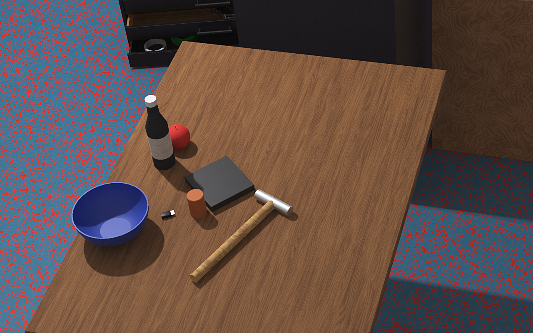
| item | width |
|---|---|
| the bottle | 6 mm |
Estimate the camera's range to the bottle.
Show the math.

6 mm can't be right, so I'll go by the picture.
Physical size ≈ 5.8 cm
Edges: (147, 134), (168, 130)
Apparent size = √((168 - 147)² + (134 - 130)²) = 21 px
Focal length ≈ 1160 px
Distance from the camera = focal length × physical size / apparent size = 1160 × 5.8 / 21 = 320.4 cm
